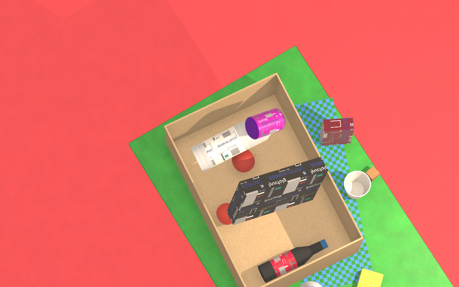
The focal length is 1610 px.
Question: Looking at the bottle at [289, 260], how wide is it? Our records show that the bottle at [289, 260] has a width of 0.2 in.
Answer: That 0.2 in doesn't fit this picture. I'd estimate 0.2 ft.

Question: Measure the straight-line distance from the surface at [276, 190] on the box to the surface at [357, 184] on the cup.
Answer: 1.2 ft

